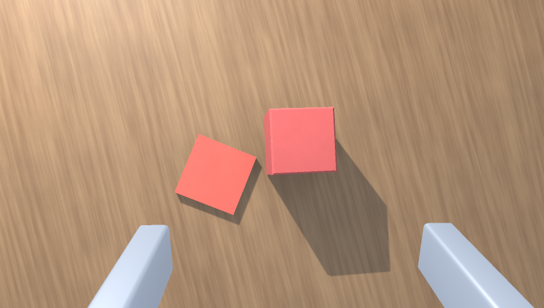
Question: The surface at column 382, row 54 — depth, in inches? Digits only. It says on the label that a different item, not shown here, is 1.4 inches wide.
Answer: 13

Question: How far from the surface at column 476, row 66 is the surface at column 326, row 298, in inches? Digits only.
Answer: 9.7

